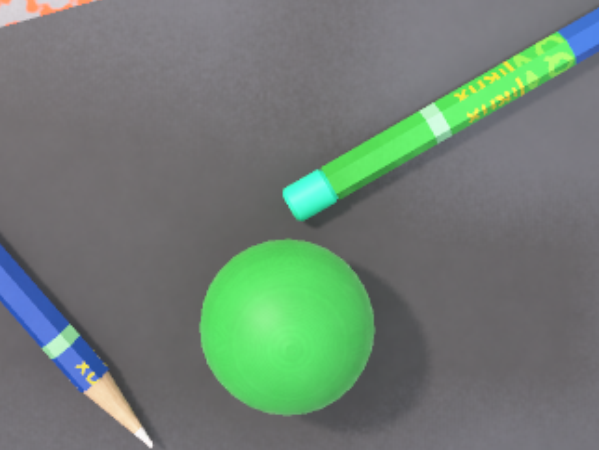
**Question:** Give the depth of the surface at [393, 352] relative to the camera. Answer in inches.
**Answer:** 12.4

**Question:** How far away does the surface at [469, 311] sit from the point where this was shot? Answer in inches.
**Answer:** 12.4

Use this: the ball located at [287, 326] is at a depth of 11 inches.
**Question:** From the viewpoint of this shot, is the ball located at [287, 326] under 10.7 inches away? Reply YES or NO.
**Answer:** NO

